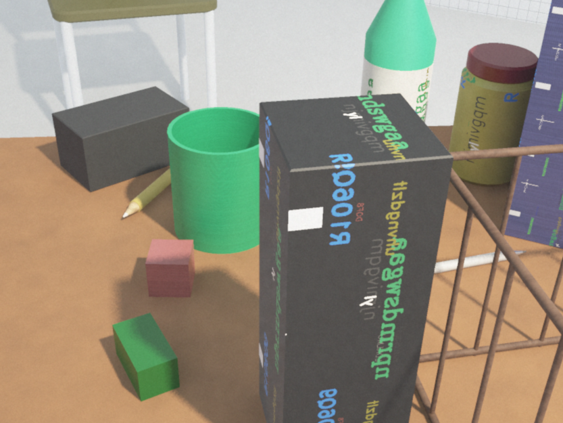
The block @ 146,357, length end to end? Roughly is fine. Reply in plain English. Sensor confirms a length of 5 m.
5 m can't be right. It looks like about 5 cm.
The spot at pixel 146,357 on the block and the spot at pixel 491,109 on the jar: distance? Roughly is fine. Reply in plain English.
Roughly 36 cm in a straight line.
